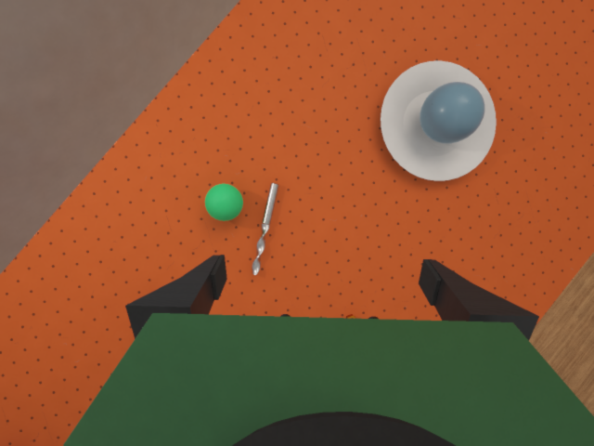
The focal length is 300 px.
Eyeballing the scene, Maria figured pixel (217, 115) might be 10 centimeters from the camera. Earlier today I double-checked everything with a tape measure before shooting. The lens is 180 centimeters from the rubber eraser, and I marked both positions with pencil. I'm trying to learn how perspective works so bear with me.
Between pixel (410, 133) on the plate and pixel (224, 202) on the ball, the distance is 24 centimeters.
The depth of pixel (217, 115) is 37 centimeters.
